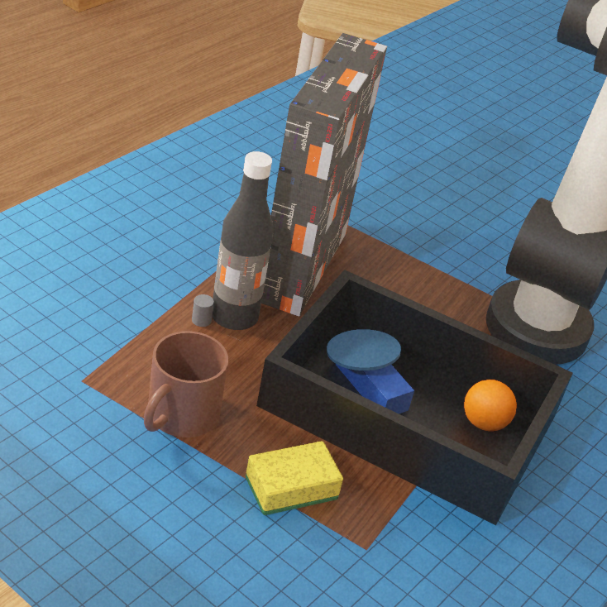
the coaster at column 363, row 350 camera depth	1.39 metres
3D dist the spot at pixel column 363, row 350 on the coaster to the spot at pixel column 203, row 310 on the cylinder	0.2 metres
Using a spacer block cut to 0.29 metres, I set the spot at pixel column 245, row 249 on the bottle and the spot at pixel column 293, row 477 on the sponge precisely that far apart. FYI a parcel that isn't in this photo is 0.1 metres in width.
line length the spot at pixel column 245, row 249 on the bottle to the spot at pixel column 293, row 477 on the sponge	0.29 metres
